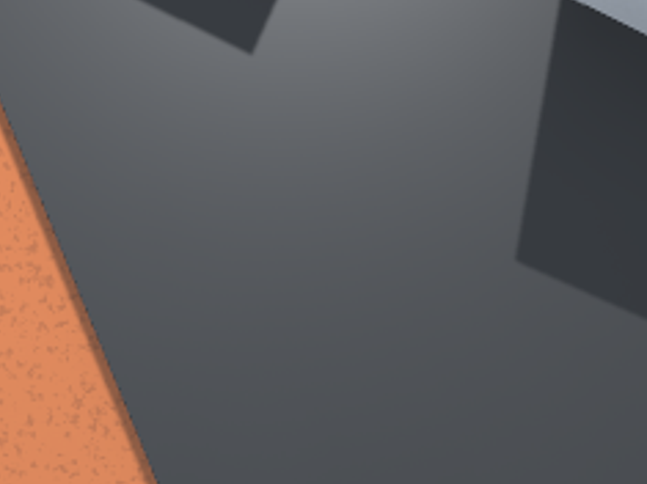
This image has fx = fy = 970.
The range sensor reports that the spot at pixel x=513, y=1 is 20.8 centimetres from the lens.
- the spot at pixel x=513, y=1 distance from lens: 20.8 centimetres
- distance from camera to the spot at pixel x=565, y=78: 20.7 centimetres
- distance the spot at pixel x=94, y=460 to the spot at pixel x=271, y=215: 5.5 centimetres
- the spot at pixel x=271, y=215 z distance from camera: 18.3 centimetres
